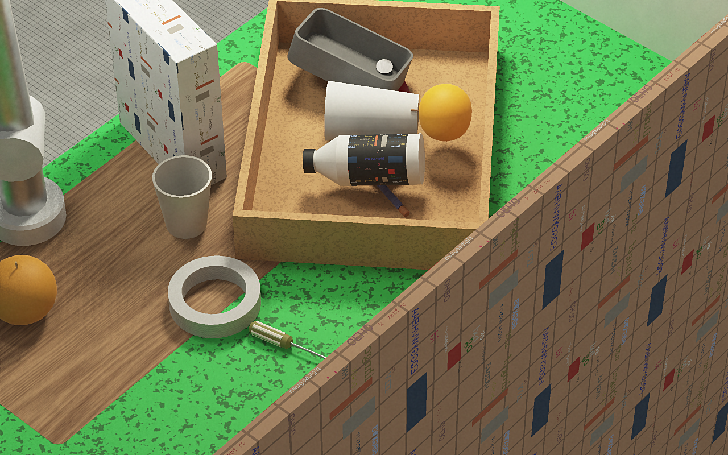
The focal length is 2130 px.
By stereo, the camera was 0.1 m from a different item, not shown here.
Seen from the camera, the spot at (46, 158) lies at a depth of 3.88 m.
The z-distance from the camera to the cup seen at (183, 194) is 2.6 m.
